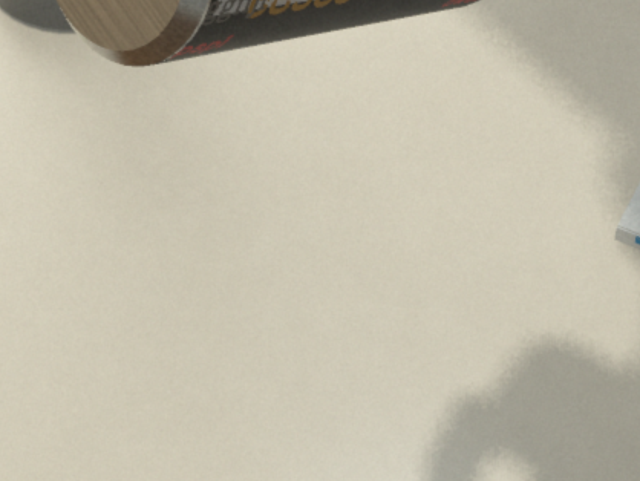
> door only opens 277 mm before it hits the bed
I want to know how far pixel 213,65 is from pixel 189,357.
184 mm
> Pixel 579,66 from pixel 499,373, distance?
195 mm
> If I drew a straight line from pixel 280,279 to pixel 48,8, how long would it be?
214 mm
